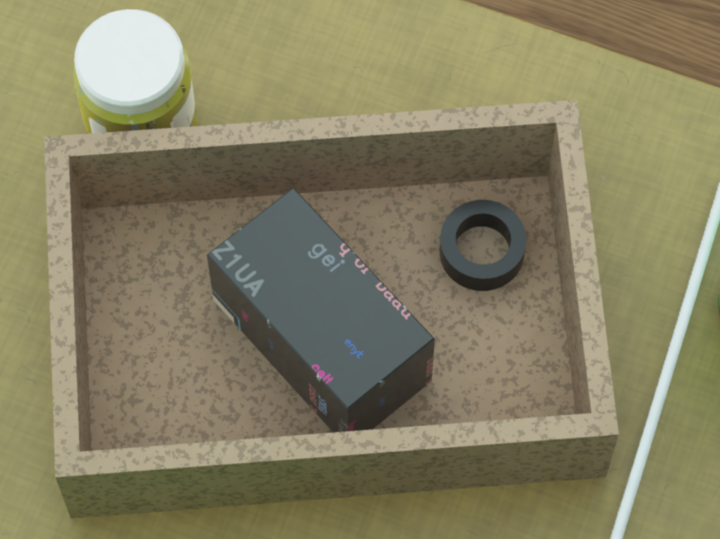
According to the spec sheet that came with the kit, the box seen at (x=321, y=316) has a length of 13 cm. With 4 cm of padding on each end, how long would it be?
21 cm

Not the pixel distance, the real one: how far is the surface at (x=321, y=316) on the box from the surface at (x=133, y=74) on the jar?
17 cm

